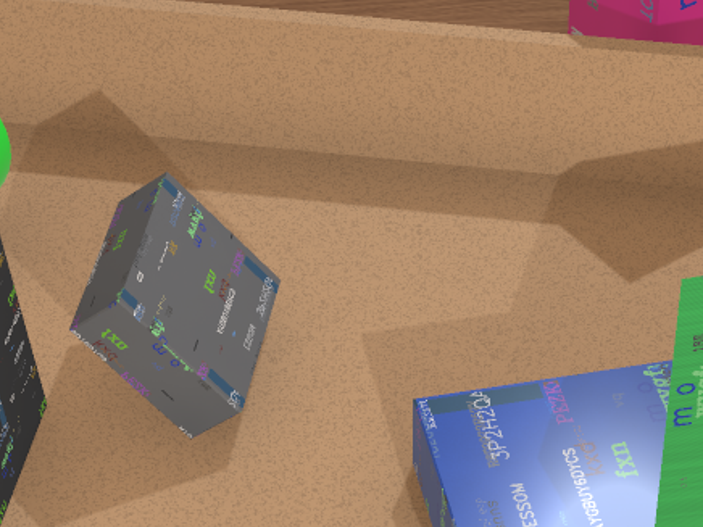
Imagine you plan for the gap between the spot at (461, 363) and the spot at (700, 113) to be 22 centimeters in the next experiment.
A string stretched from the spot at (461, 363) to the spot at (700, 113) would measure 16 centimeters.
